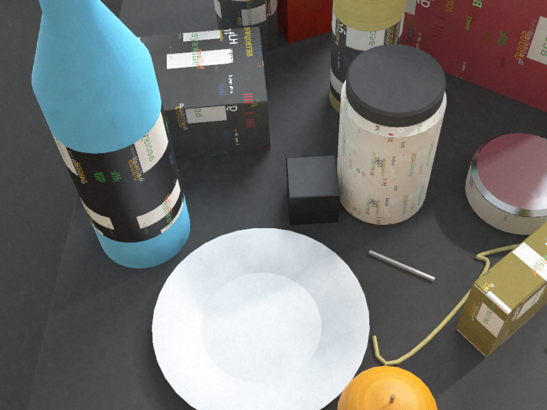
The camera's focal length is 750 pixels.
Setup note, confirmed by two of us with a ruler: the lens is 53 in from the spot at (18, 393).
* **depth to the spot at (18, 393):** 53 in
